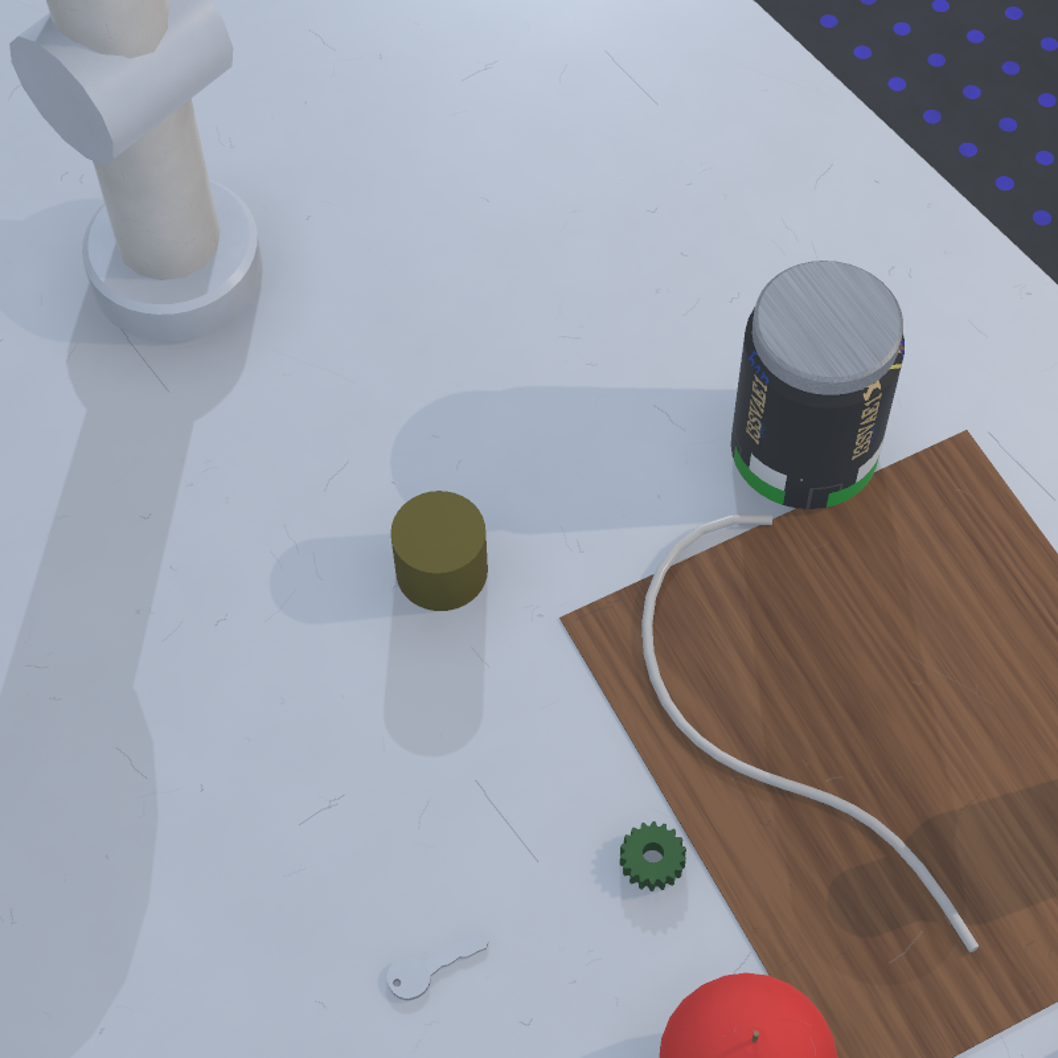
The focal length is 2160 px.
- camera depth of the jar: 1073 millimetres.
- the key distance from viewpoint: 1049 millimetres.
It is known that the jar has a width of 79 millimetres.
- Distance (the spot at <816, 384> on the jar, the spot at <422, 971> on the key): 348 millimetres.
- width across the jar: 79 millimetres.
